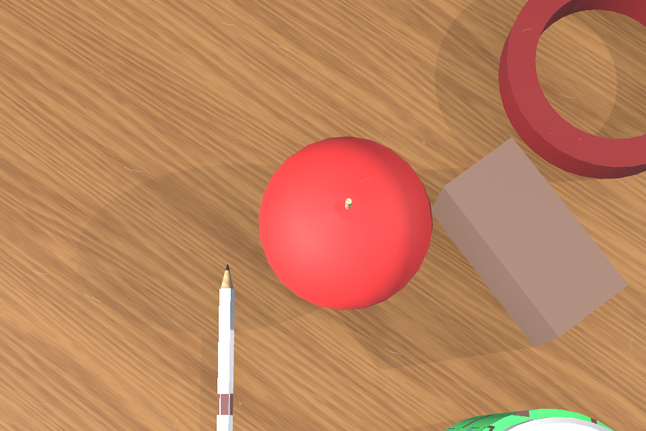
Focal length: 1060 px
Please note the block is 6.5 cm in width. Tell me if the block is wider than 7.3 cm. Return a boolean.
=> false
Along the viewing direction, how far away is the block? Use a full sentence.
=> The depth at the block is 36.9 cm.
